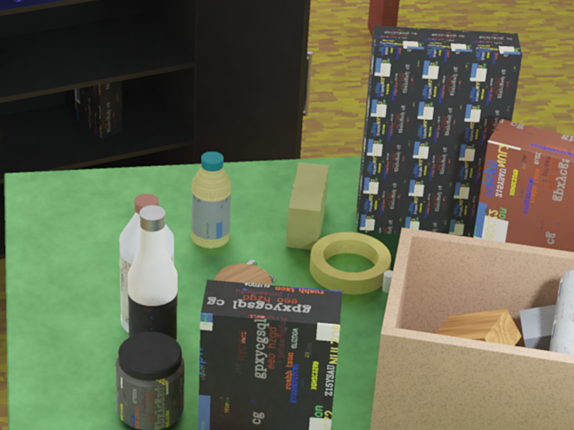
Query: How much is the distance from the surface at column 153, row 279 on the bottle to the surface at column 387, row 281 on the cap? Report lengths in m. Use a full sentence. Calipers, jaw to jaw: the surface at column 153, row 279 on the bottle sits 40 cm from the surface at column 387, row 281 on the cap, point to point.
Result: The surface at column 153, row 279 on the bottle and the surface at column 387, row 281 on the cap are 0.4 m apart.
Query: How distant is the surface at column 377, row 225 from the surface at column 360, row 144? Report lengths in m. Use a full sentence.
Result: The 3D distance between the surface at column 360, row 144 and the surface at column 377, row 225 comes to 1.84 m.
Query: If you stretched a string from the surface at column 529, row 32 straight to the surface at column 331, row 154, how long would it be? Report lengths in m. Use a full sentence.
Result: The segment joining the surface at column 529, row 32 and the surface at column 331, row 154 has a length of 0.98 m.
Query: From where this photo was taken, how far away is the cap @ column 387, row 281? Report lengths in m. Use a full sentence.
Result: The camera sees the cap @ column 387, row 281 at a depth of 2.13 m.
